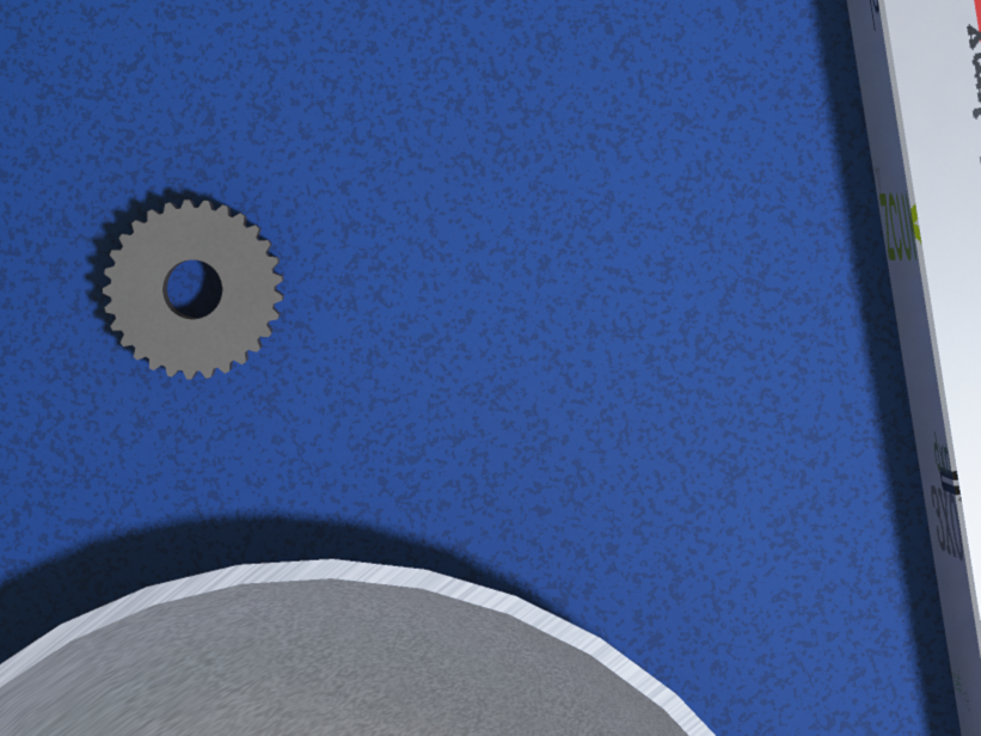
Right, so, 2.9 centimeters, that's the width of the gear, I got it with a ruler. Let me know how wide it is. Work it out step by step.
Actual size ~ 2.9 cm (your figure)
So the width is 2.9 cm.
